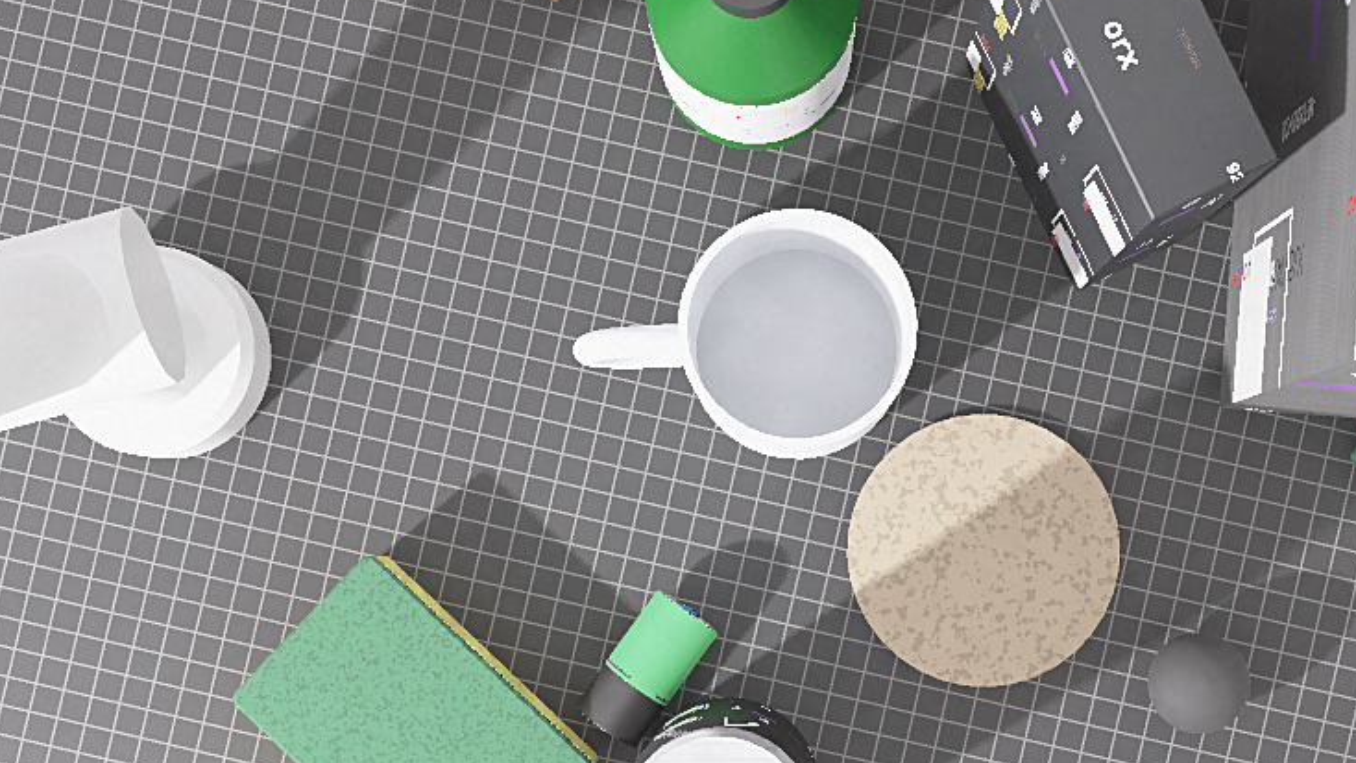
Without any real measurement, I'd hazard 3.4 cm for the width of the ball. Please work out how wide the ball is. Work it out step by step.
Distance ~ 84.0 cm
Opposite edges: (1163, 647), (1233, 717)
Span in the image = sqrt((1233 - 1163)**2 + (717 - 647)**2) = 99 px
Focal length ~ 2450 px
True span = distance * span in the image / focal length = 84.0 * 99 / 2450 = 3.4 cm
